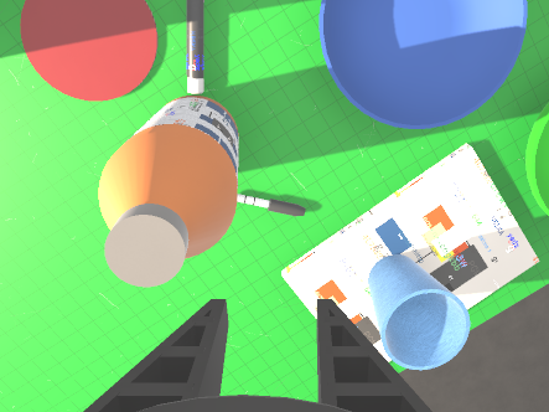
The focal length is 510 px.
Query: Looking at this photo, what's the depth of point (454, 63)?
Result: 38.7 cm
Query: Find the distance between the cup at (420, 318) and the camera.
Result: 41.8 cm
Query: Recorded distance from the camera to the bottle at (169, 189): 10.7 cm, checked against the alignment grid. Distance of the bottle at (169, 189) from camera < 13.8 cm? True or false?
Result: true
